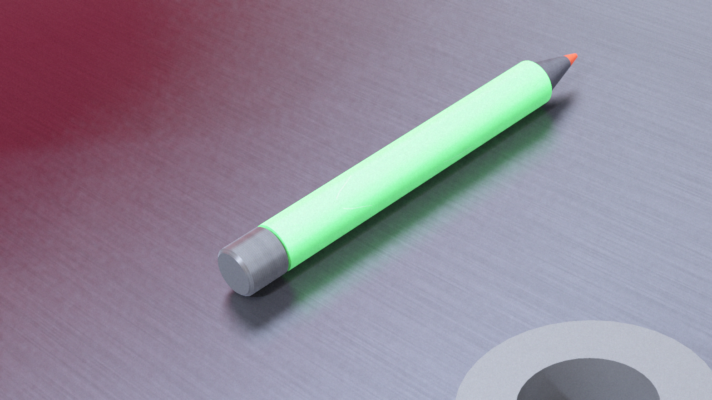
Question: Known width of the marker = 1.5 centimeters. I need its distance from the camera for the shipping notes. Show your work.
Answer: True size = 1.5 cm, as given
Endpoints: (387, 145), (413, 188)
Apparent size = √((413 - 387)² + (188 - 145)²) = 50 px
Focal length ≈ 1530 px
Depth = focal length × true size / apparent size = 1530 × 1.5 / 50 = 45.9 cm
